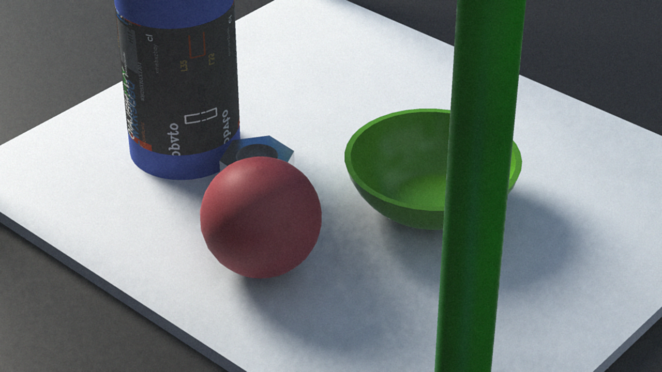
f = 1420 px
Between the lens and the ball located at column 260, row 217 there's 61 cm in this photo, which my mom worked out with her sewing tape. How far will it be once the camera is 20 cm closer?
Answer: 41 cm
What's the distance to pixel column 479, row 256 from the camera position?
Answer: Roughly 45.3 cm
